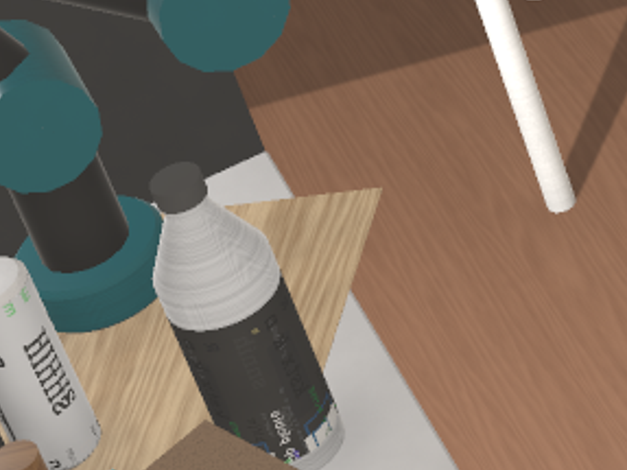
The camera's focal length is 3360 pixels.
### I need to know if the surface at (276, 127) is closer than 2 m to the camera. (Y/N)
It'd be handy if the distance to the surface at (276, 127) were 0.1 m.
N.

